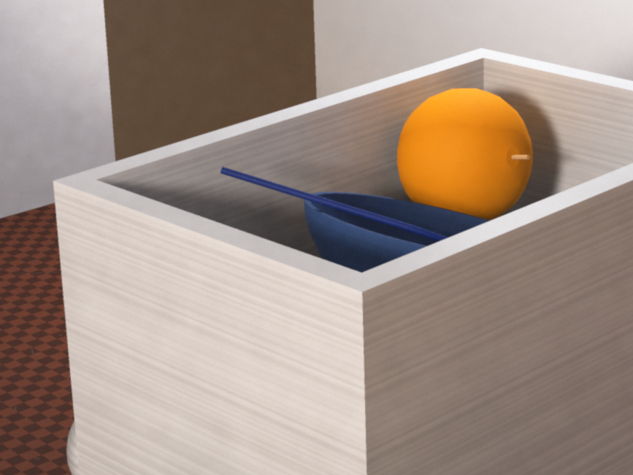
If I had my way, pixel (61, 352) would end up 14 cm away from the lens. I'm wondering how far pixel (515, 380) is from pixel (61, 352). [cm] Around 47.8 cm.
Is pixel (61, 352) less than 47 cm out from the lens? No.
